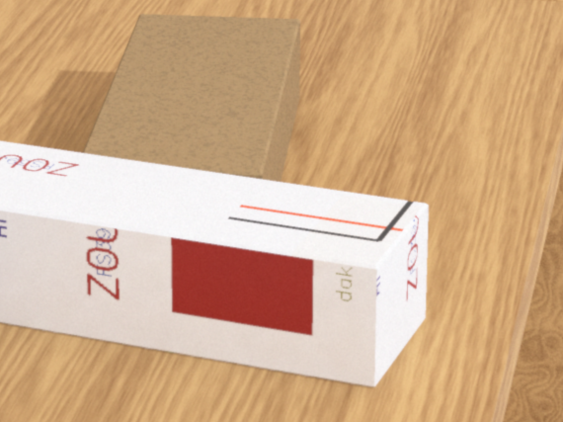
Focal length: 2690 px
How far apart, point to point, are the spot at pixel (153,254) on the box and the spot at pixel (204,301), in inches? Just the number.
0.8

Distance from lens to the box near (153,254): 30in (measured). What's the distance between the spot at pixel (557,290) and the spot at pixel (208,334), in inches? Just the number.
14.4

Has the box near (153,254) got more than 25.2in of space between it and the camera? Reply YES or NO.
YES

